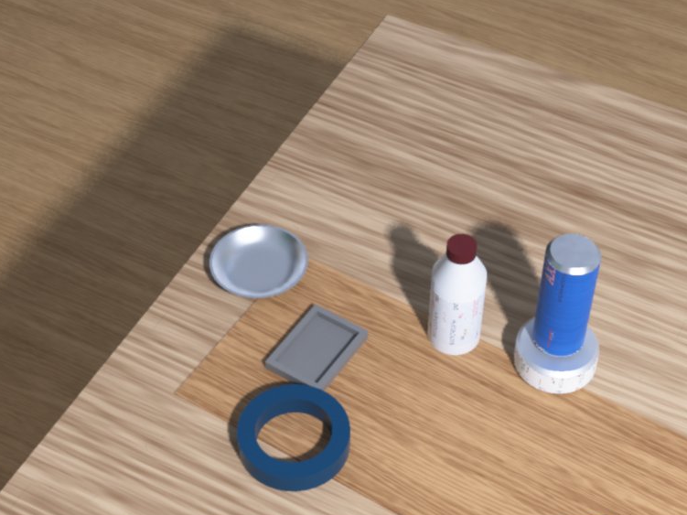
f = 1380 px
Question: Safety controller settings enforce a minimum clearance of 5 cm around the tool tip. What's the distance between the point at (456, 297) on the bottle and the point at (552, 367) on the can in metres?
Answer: Around 0.12 m, point to point.

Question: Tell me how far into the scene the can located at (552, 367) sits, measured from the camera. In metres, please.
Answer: Roughly 1.4 m.

